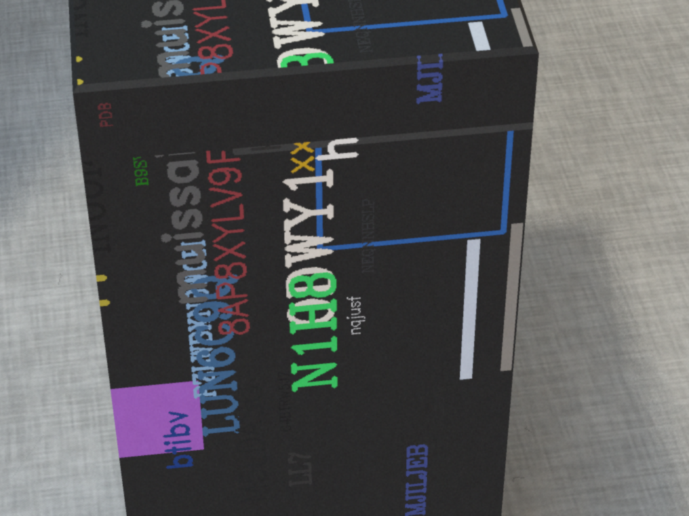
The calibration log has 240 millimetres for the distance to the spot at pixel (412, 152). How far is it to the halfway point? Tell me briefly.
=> That would be 120 millimetres.
